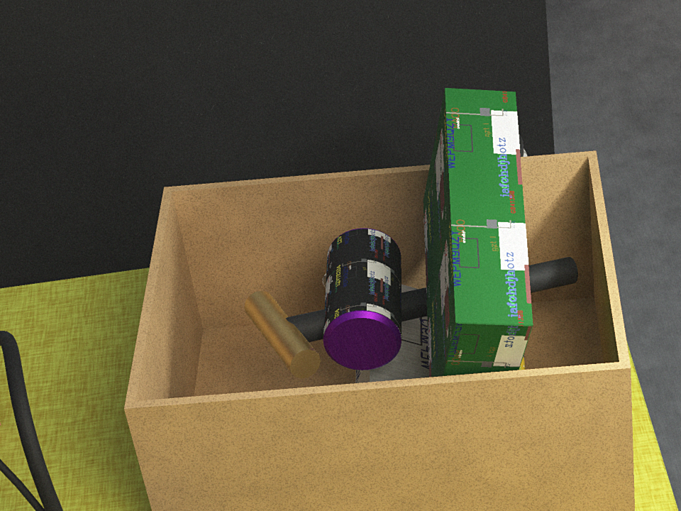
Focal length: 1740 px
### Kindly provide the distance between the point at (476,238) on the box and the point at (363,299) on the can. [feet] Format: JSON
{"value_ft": 0.5}

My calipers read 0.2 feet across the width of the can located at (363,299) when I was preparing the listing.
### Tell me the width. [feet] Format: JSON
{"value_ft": 0.2}

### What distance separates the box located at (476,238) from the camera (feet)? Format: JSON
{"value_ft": 4.2}

